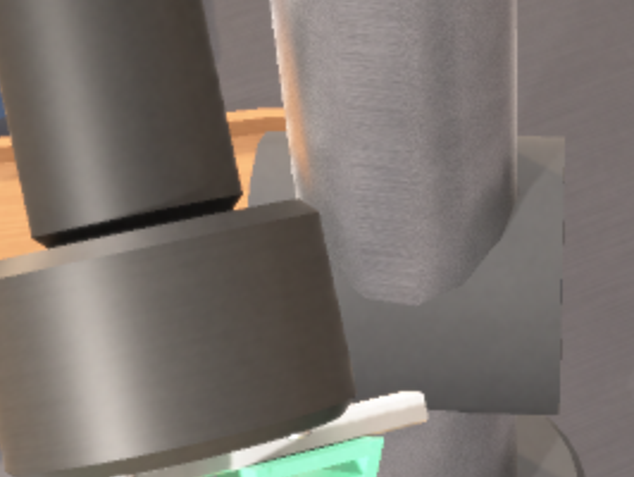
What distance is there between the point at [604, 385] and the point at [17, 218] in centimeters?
approx. 31.2 cm
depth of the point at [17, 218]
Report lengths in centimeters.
approx. 110.2 cm
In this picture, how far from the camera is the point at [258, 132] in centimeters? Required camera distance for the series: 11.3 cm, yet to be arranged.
approx. 114.3 cm
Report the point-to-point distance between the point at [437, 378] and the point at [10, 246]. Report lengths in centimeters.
approx. 35.8 cm
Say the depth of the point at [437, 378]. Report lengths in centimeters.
approx. 78.9 cm
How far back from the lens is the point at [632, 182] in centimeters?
approx. 110 cm
